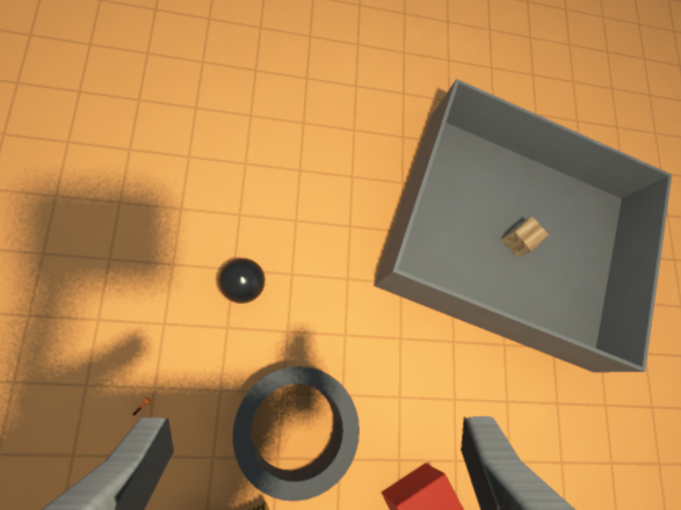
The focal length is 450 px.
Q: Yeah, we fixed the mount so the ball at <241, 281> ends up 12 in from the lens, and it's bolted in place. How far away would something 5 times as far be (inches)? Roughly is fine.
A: 60 in.
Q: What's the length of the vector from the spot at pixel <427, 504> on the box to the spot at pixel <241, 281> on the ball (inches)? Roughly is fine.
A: 7 in.
